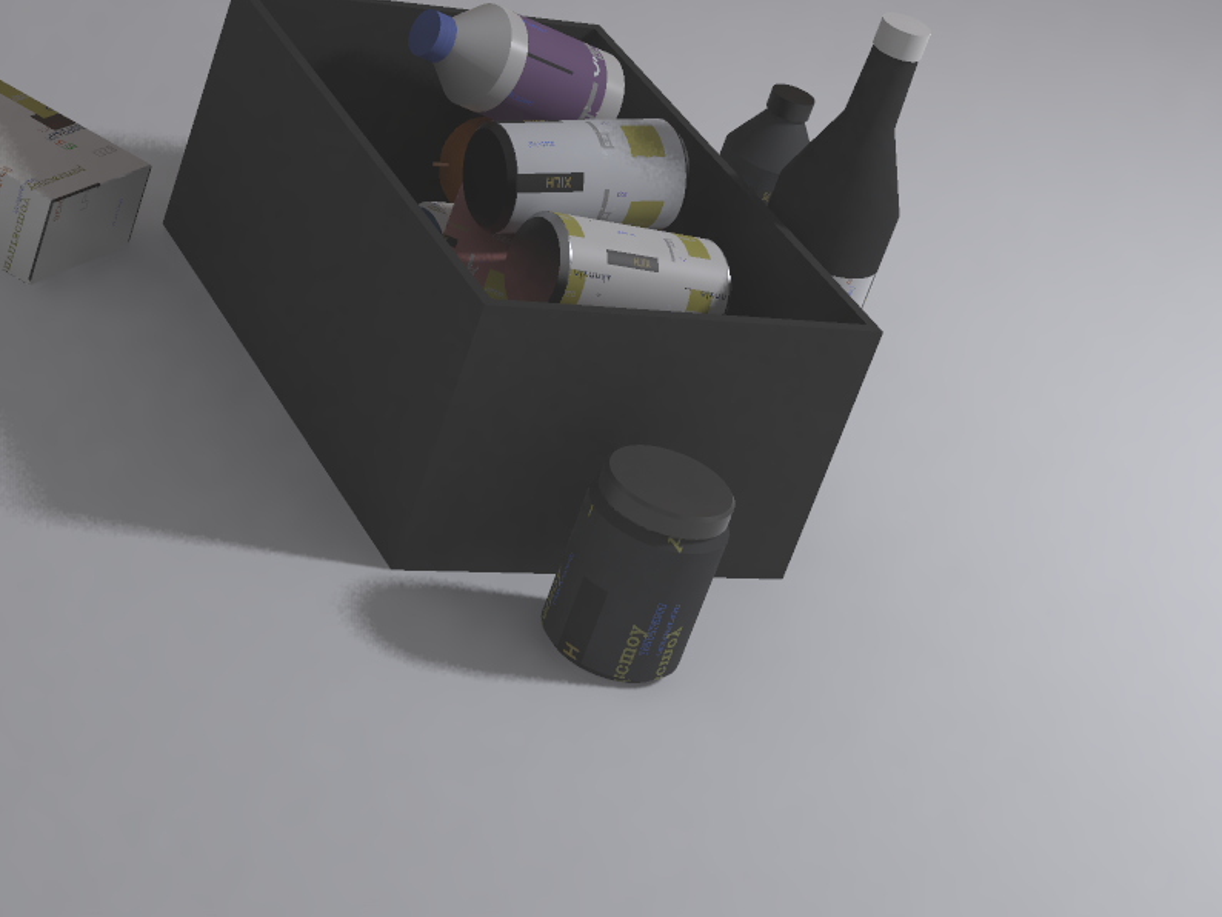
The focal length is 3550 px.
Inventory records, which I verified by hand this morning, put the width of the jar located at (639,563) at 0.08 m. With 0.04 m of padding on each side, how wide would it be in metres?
0.16
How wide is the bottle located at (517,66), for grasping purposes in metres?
0.07
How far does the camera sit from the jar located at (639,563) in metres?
1.91
